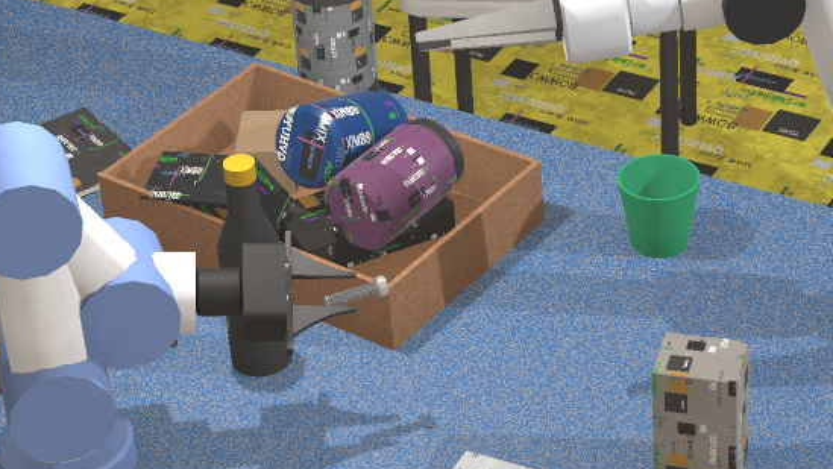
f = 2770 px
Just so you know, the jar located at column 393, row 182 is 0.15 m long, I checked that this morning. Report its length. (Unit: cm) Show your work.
Physical span = 15.0 cm (given)
There's nothing to calculate: the length is 15.0 cm.
